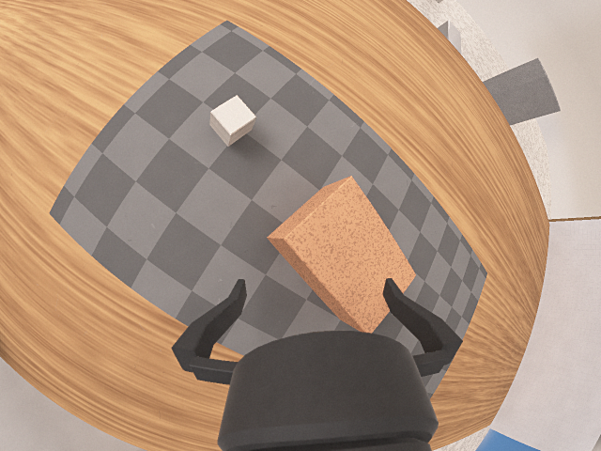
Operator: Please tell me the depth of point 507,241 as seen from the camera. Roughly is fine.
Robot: Estimated at 0.36 m.
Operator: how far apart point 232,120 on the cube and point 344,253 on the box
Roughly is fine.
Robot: About 0.12 m apart.
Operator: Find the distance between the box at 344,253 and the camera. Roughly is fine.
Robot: About 0.16 m.
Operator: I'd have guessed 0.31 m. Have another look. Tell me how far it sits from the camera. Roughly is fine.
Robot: Looks like 0.16 m.
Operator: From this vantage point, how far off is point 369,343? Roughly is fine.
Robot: Point 369,343 sits about 0.06 m away.
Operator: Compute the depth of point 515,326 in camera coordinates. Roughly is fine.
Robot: Its depth is about 0.4 m.
